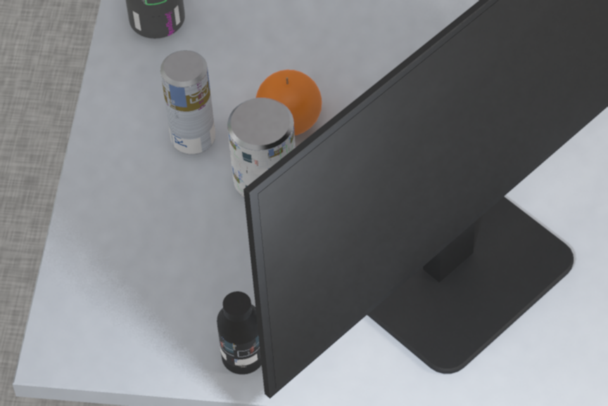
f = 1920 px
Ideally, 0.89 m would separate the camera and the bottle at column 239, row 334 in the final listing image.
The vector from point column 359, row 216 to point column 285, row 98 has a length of 0.39 m.
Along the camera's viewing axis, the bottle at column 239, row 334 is 2.02 m out.
